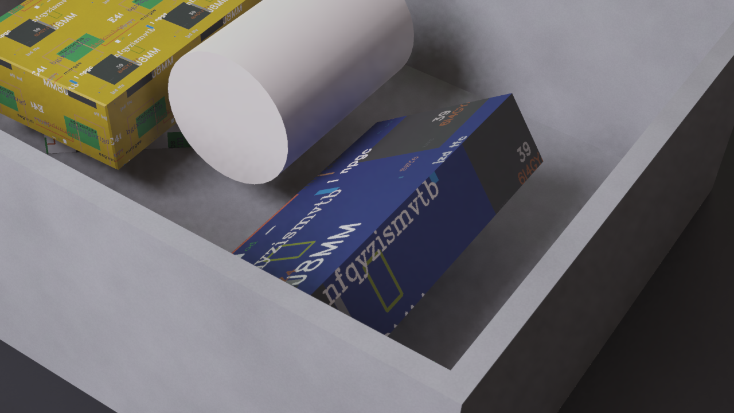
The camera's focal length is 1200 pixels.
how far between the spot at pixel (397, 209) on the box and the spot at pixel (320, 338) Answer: 10.8 cm.
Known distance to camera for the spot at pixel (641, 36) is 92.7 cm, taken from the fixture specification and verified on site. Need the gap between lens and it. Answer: 92.7 cm.
